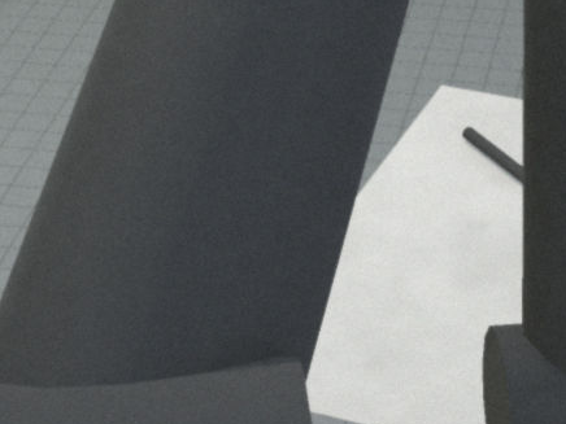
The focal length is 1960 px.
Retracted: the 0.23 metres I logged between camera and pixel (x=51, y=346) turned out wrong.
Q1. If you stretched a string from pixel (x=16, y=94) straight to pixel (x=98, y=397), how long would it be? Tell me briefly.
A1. Straight-line distance, pixel (x=16, y=94) to pixel (x=98, y=397): 2.588 metres.

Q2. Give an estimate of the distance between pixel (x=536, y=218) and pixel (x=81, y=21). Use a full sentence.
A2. From pixel (x=536, y=218) to pixel (x=81, y=21) it is 2.416 metres.

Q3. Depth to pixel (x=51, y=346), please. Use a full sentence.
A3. The camera sees pixel (x=51, y=346) at a depth of 0.246 metres.

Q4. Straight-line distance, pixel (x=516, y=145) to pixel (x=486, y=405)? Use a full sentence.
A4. Between pixel (x=516, y=145) and pixel (x=486, y=405), the distance is 0.335 metres.

